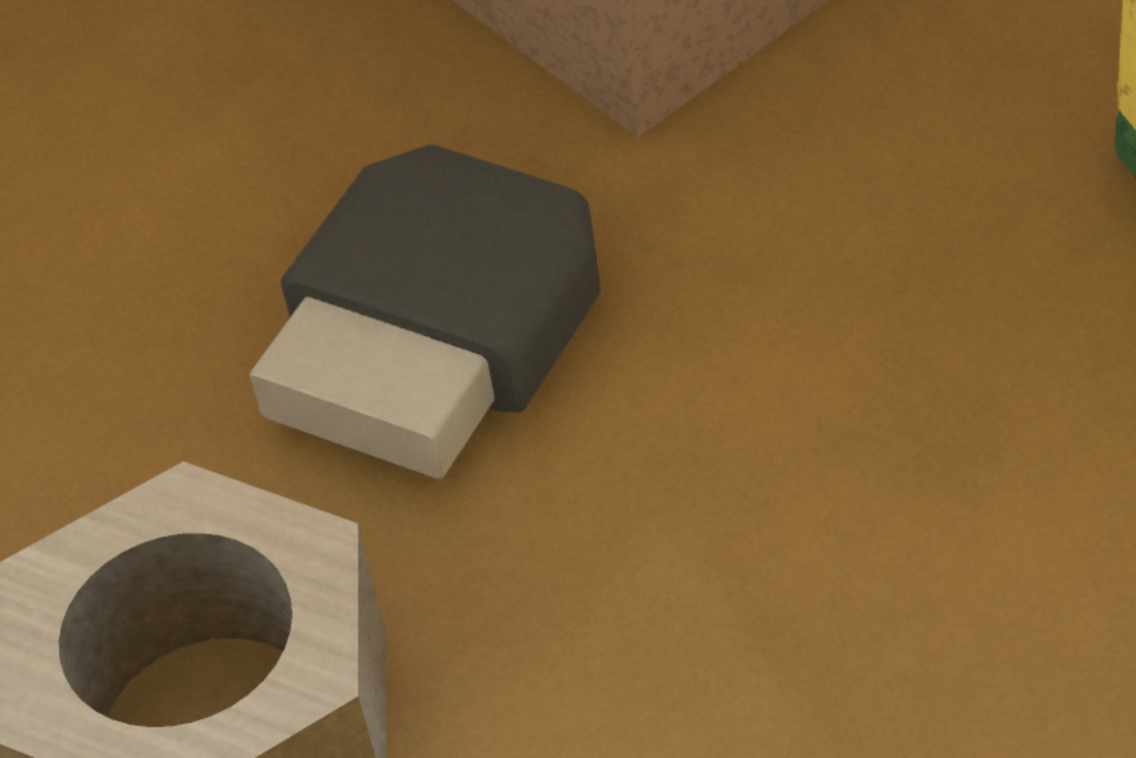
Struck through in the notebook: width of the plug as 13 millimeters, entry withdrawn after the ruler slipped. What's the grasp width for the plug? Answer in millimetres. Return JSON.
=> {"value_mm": 28}
